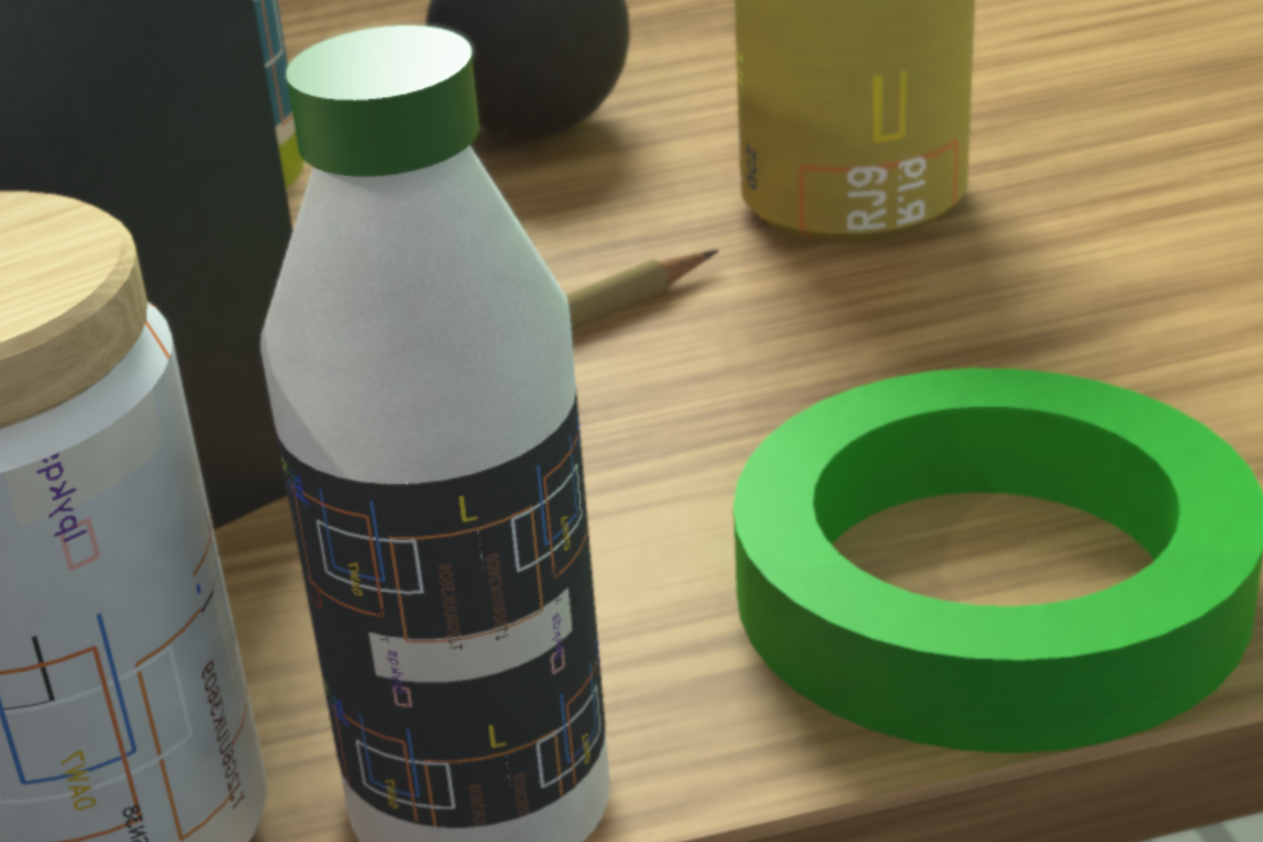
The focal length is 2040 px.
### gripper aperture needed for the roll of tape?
4.1 inches

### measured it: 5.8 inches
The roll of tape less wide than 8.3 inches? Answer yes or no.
yes

